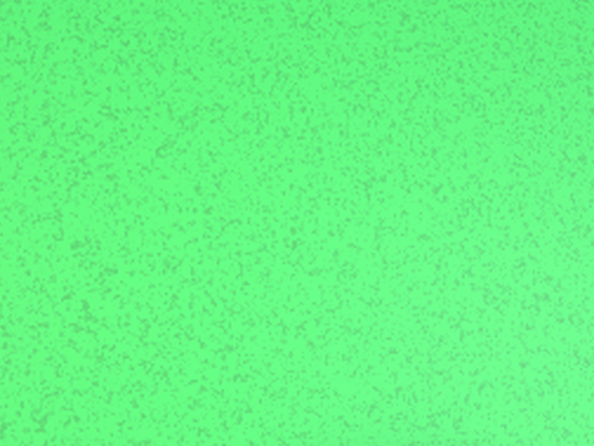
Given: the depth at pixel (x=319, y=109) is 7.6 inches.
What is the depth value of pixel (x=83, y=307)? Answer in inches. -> 6.8 inches.
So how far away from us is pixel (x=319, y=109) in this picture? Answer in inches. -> 7.6 inches from the camera.
